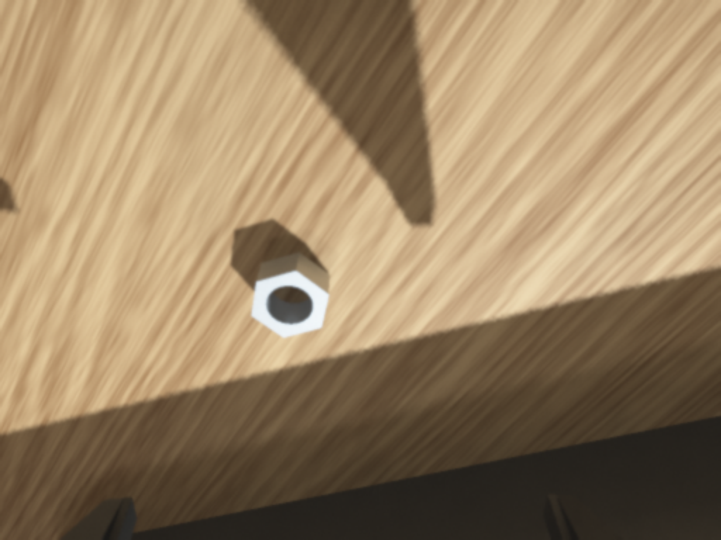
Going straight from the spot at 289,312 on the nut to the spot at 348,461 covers 1.8 inches.
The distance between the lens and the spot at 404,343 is 5 inches.
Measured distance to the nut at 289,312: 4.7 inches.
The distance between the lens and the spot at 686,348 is 5 inches.
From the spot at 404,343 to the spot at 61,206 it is 2.7 inches.
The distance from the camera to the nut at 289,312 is 4.7 inches.
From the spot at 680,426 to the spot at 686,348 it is 0.8 inches.
